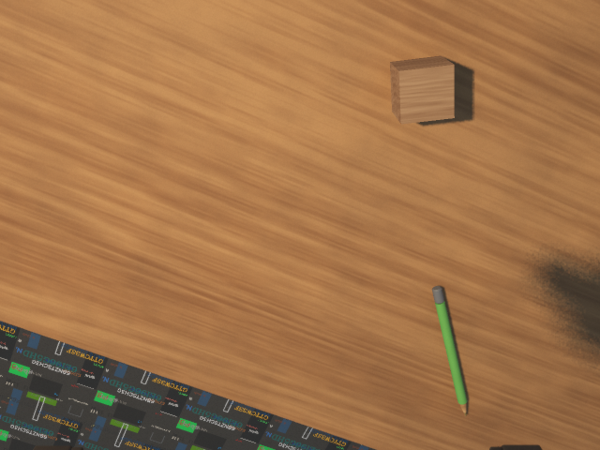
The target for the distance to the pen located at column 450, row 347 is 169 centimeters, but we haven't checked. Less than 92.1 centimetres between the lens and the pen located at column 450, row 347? yes
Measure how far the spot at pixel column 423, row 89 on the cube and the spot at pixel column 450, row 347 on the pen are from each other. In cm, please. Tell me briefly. It's about 20 centimetres.
